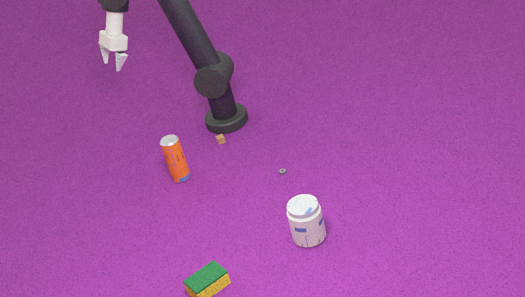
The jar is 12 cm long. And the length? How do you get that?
Actual span = 12.0 cm (given)
So the length is 12.0 cm.
